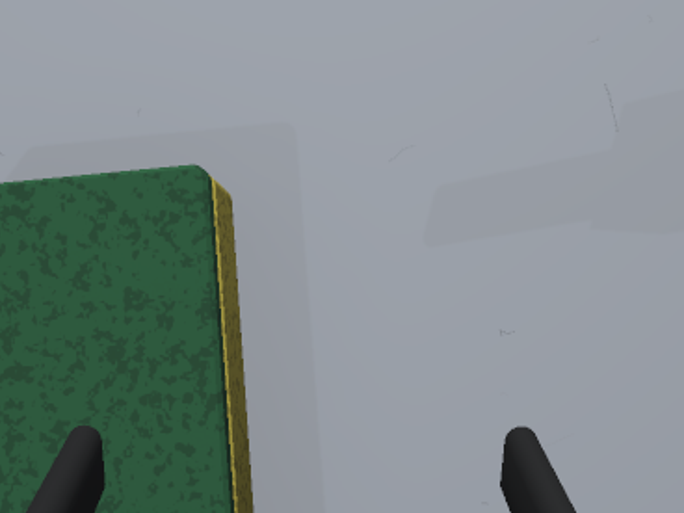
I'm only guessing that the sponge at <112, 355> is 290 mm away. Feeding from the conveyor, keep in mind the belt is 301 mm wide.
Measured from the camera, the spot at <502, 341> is 196 mm away.
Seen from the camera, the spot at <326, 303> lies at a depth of 200 mm.
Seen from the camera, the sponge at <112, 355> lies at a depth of 173 mm.
